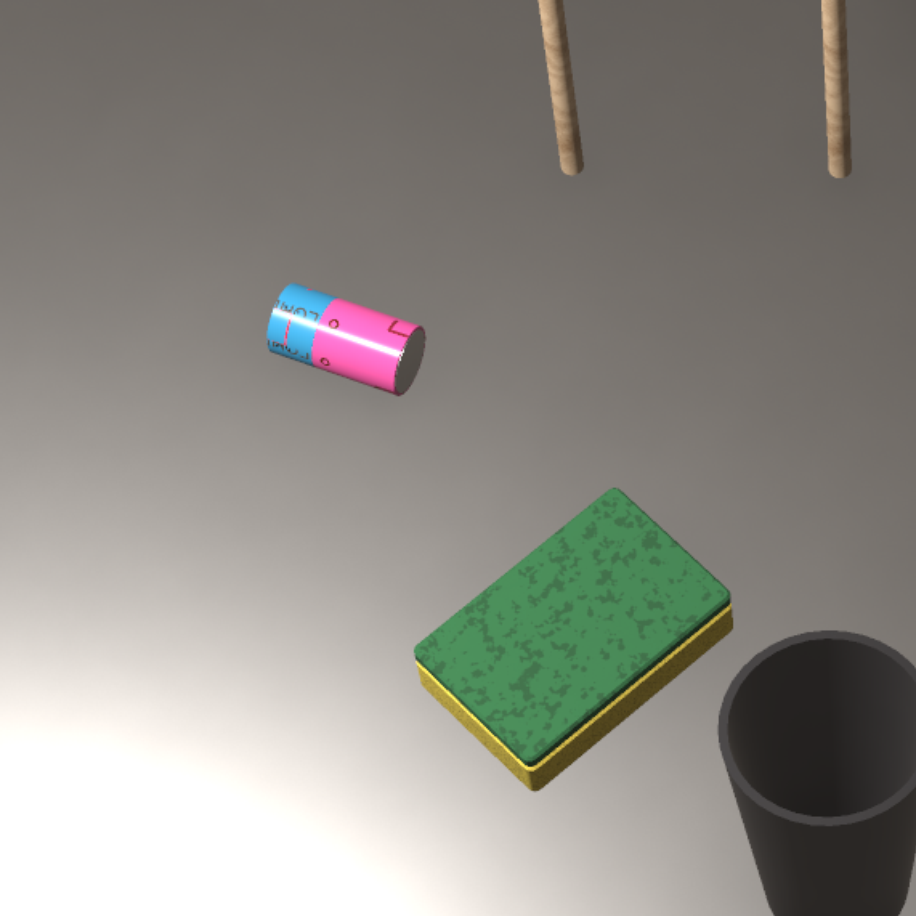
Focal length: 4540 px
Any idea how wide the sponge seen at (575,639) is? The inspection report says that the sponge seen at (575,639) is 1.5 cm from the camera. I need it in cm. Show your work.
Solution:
1.5 cm can't be right, so I'll go by the picture.
Distance ≈ 154.3 cm
Endpoints: (515, 565), (635, 709)
Apparent span = √((635 − 515)² + (709 − 565)²) = 187 px
True span = distance × apparent span ÷ focal length = 154.3 × 187 ÷ 4540 = 6.4 cm
